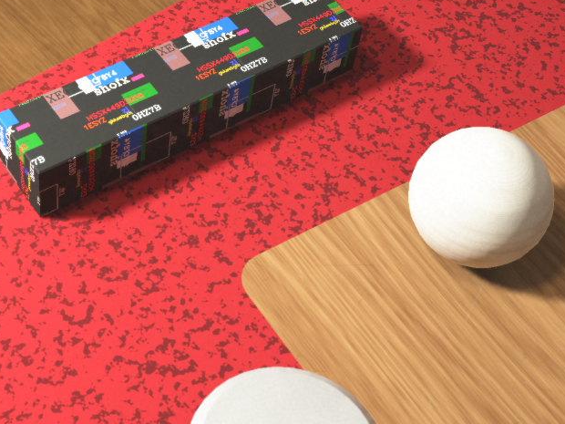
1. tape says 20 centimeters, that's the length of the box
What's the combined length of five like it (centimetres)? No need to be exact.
100 centimeters
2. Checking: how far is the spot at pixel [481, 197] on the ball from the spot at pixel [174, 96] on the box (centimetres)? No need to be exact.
16 centimeters
